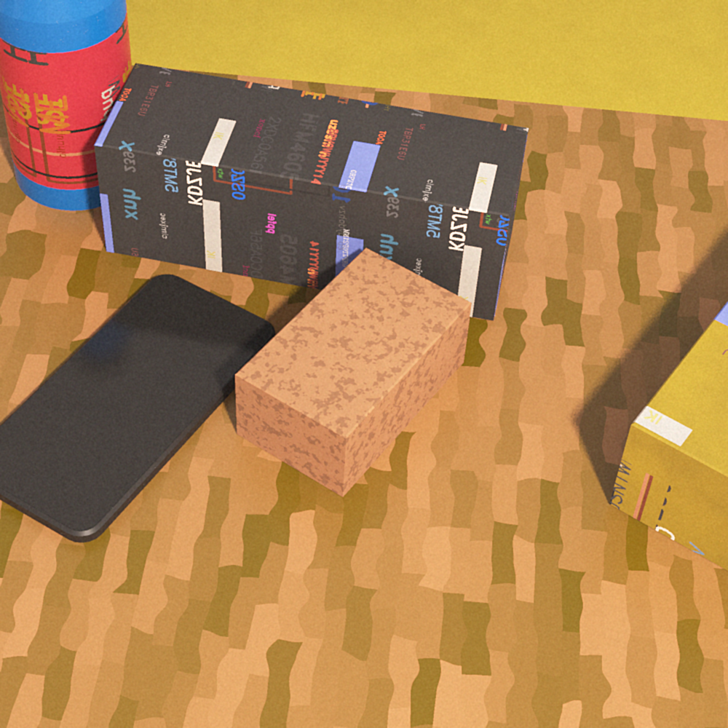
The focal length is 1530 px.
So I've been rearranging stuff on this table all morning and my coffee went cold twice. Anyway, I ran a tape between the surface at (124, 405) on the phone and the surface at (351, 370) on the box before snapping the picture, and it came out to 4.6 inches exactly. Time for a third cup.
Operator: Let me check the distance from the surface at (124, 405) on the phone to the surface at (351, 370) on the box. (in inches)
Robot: 4.6 inches
